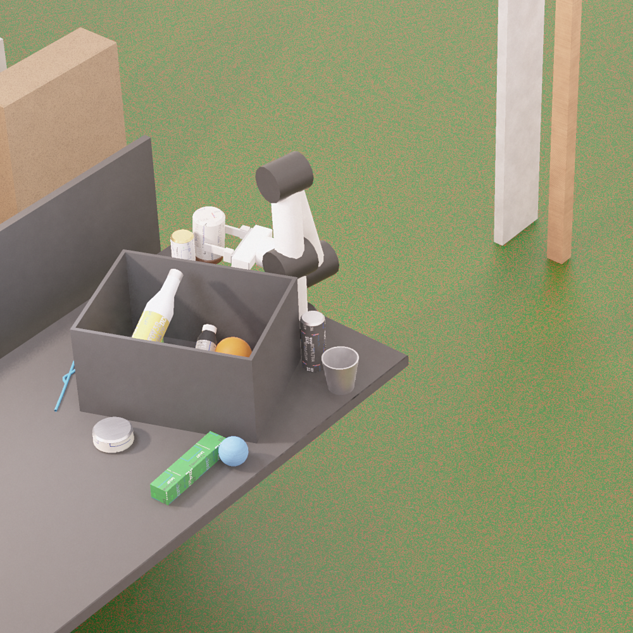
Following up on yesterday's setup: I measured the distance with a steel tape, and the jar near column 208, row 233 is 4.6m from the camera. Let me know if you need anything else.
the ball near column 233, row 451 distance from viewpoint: 4.2m.
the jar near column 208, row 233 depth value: 4.6m.
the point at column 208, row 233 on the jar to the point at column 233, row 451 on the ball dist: 0.6m.
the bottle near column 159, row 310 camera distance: 4.3m.
